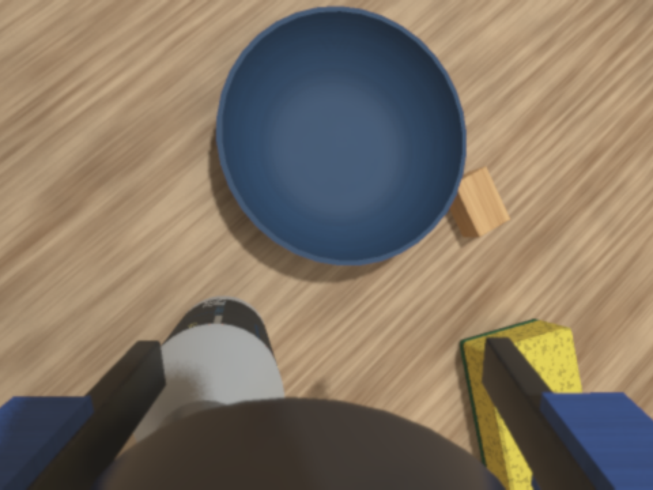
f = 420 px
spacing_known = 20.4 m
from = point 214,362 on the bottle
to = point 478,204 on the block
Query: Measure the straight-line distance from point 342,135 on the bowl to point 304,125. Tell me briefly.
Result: Roughly 2.6cm in a straight line.
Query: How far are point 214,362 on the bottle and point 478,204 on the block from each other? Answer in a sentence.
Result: Roughly 20.4cm. The 20.4 m figure must have the wrong number or unit.
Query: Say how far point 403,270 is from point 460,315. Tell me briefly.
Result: Around 5.5cm.
